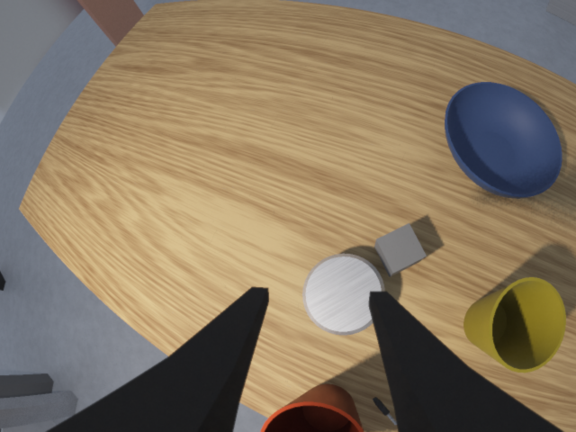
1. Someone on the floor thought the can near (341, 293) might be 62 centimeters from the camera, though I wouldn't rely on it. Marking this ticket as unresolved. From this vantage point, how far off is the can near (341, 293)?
29.5 centimeters
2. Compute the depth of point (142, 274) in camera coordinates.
39.6 centimeters
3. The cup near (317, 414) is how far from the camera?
28.9 centimeters
